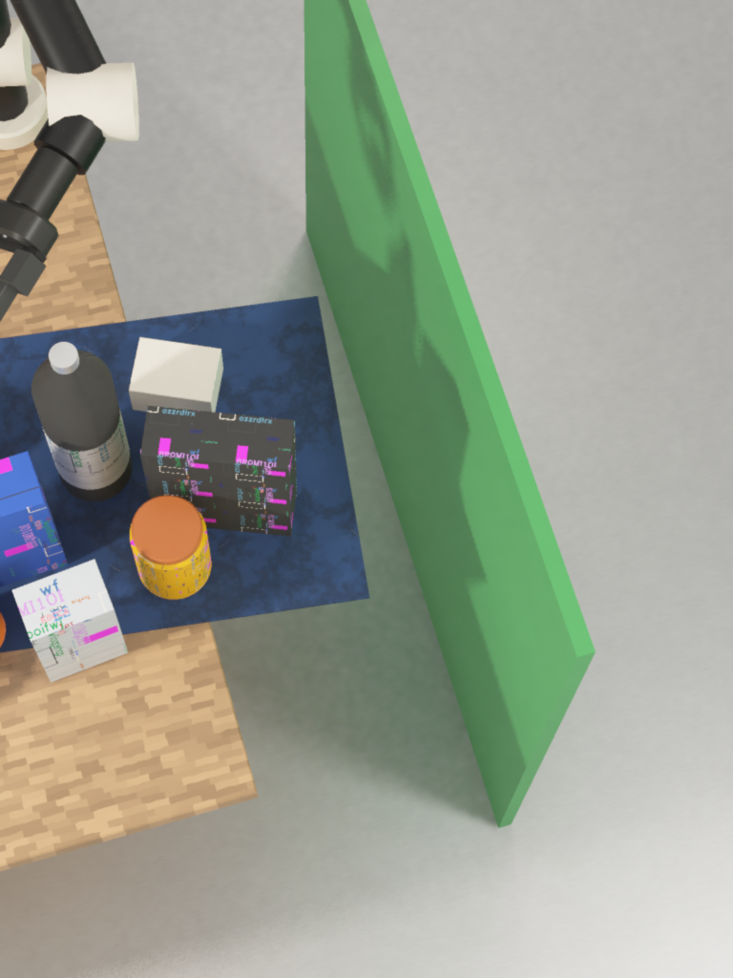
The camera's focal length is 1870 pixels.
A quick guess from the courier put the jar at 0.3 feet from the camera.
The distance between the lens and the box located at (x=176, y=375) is 7.3 feet.
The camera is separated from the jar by 6.8 feet.
